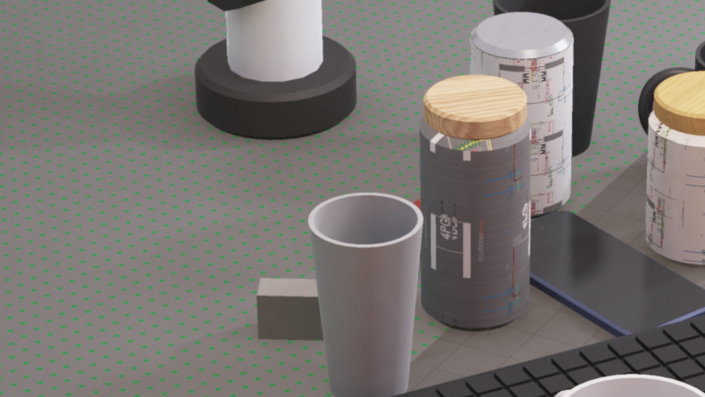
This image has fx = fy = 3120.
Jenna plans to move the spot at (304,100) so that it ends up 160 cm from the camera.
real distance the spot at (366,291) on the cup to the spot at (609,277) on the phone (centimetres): 22
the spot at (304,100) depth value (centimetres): 213
